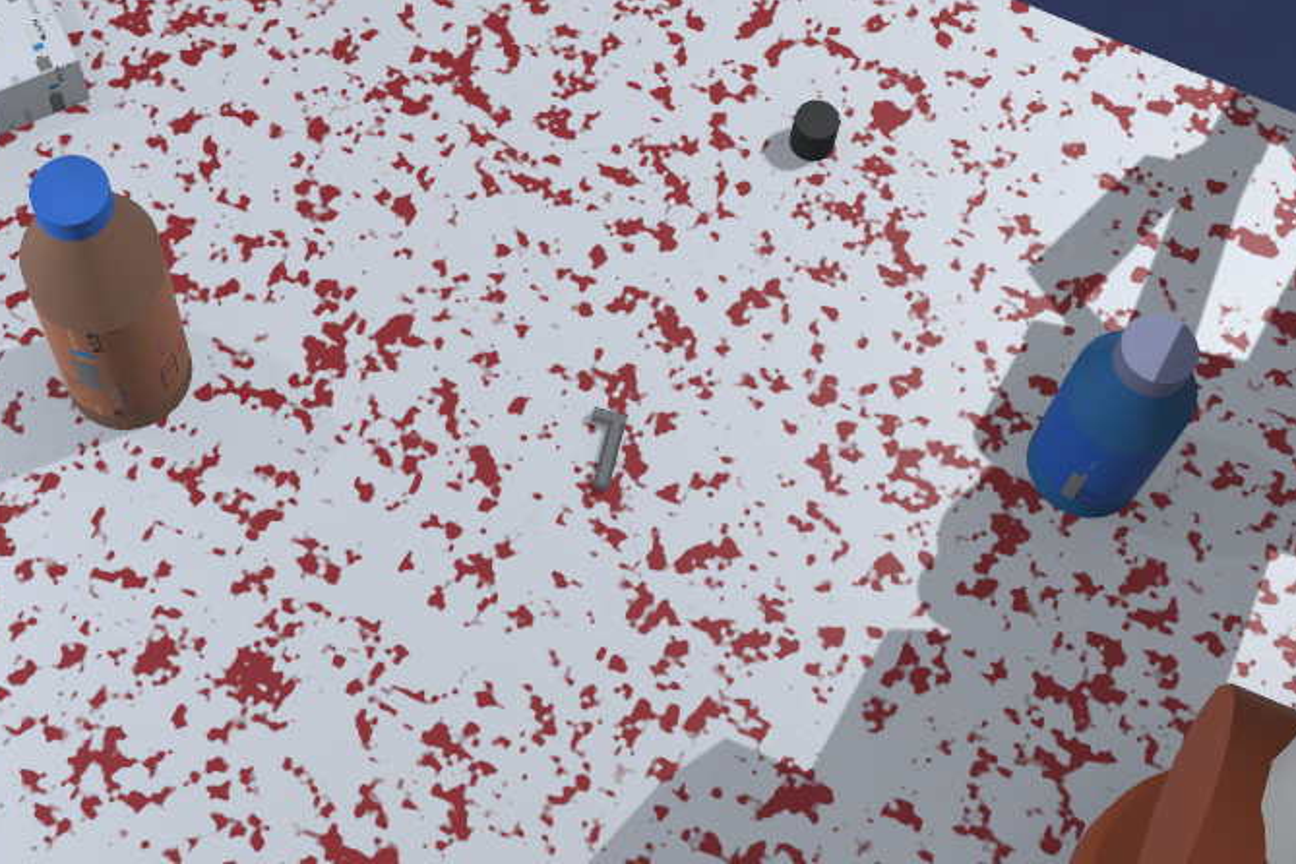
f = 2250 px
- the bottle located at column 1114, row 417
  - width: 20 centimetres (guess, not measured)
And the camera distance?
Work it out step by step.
True size ~ 4.8 cm
Edges: (1064, 382), (1171, 446)
Size in pixels = sqrt((1171 - 1064)**2 + (446 - 382)**2) = 125 px
Distance = focal length * true size / size in pixels = 2250 * 4.8 / 125 = 86.4 cm
